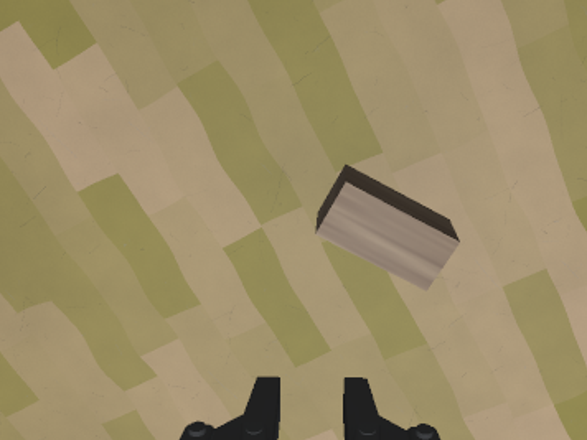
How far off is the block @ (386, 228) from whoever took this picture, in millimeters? Around 262 mm
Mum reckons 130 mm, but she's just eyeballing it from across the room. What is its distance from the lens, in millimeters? Around 262 mm
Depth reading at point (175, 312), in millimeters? Around 318 mm
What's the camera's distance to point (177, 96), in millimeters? Around 277 mm
